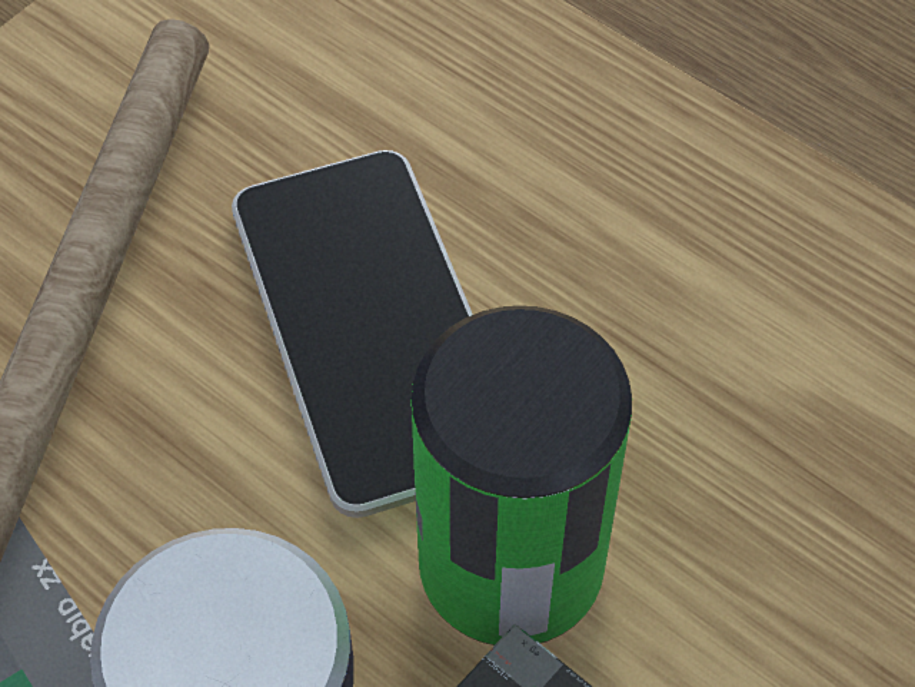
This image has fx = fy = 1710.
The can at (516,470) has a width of 6 cm.
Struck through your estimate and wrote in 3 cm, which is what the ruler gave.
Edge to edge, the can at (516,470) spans 3 cm.
